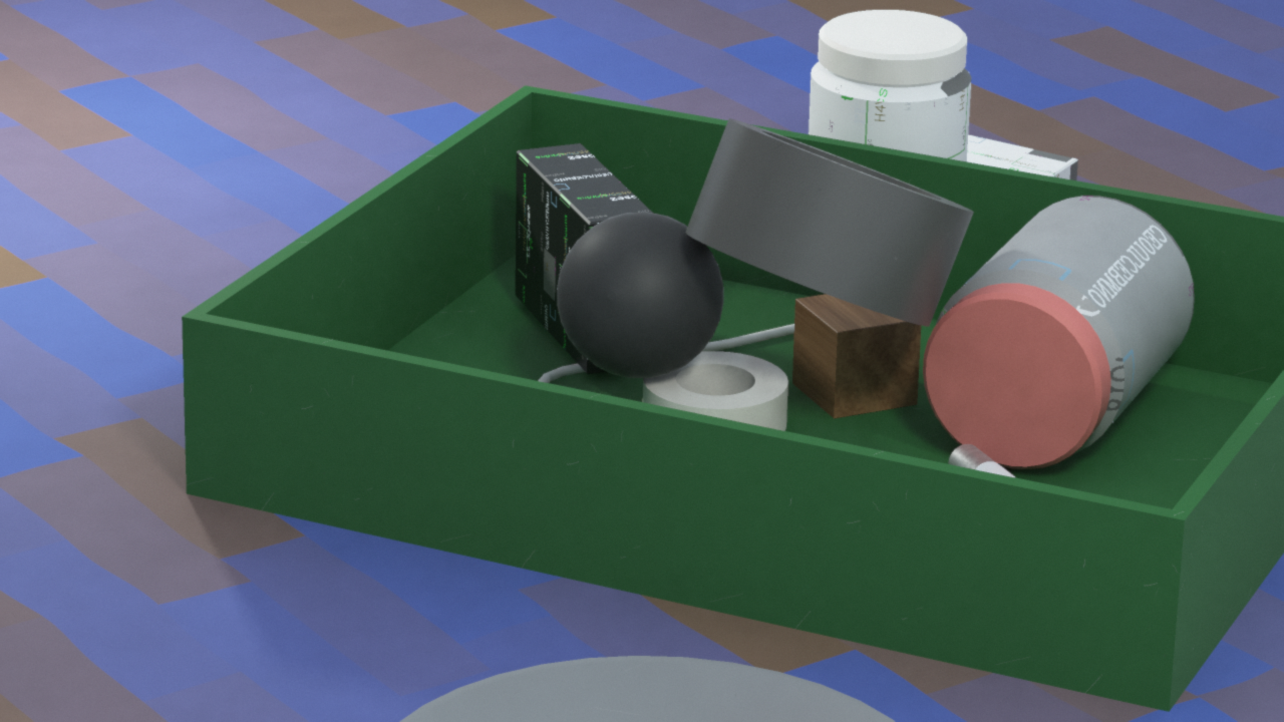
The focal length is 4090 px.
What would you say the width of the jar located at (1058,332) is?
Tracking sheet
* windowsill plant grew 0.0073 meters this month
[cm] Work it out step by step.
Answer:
Depth ≈ 161.3 cm
Endpoints: (987, 261), (1128, 403)
Apparent size = √((1128 - 987)² + (403 - 261)²) = 200 px
True size = depth · apparent size / focal length = 161.3 · 200 / 4090 = 7.9 cm
